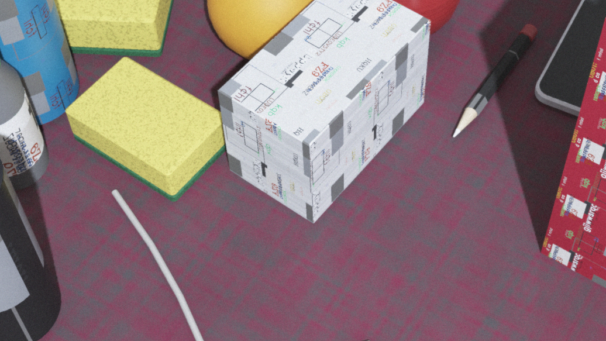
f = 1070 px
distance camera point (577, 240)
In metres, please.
0.596 meters

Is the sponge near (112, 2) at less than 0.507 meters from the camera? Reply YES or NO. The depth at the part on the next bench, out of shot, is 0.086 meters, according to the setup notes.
NO

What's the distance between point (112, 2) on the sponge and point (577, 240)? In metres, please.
0.336 meters

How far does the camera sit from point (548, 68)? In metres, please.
0.7 meters

